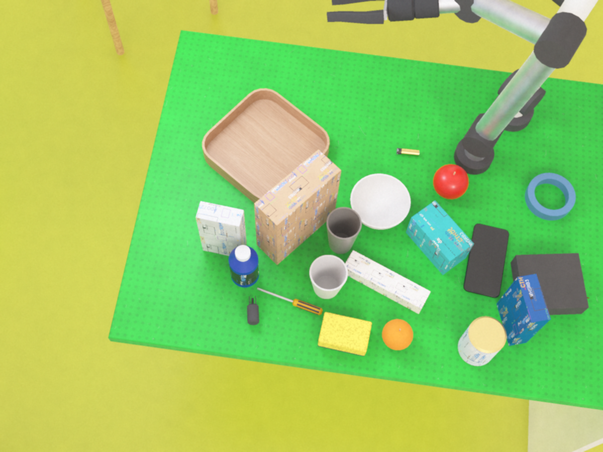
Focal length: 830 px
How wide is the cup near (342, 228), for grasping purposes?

Around 7 cm, I'd say.

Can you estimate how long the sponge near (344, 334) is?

It comes to about 10 cm.

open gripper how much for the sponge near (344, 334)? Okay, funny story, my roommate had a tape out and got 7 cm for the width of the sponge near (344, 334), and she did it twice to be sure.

7 cm wide.

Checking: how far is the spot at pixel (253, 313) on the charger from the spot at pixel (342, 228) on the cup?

It comes to 27 cm.

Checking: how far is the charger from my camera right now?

172 cm from the camera.

